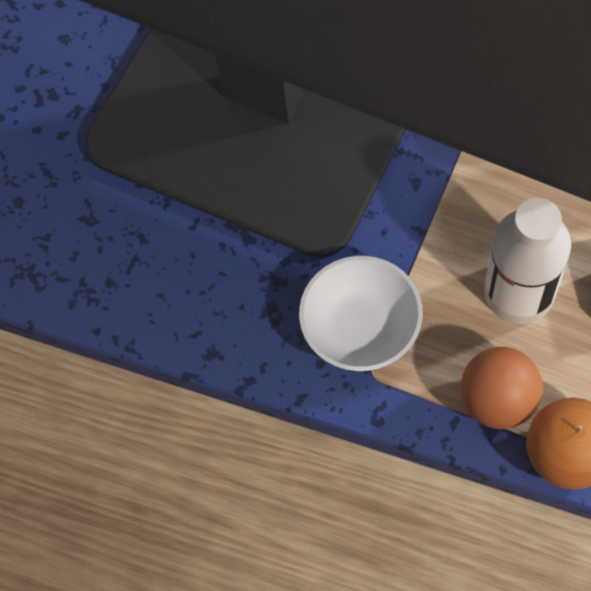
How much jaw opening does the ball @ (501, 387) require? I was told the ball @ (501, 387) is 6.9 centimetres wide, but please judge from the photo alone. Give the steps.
Depth ≈ 88.0 cm
Edge pixels: (461, 387), (542, 387)
Apparent span = 542 - 461 = 81 px
Focal length ≈ 1300 px
True span = depth * apparent span / focal length = 88.0 * 81 / 1300 = 5.5 cm
